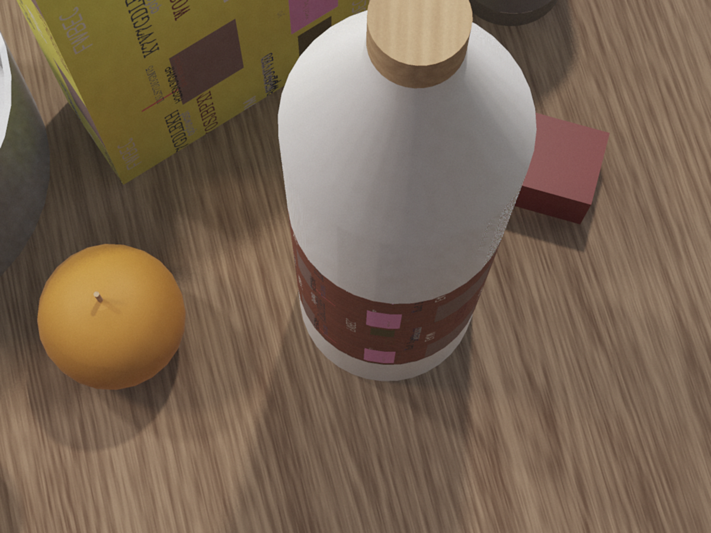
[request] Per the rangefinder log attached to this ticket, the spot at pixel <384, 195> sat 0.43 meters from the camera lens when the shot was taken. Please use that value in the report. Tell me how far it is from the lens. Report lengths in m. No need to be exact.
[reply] Using the given value, 0.43 meters.
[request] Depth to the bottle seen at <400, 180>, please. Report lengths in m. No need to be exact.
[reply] Depth: 0.42 meters.
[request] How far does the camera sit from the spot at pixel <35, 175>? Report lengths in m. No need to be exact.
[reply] 0.67 meters from the camera.
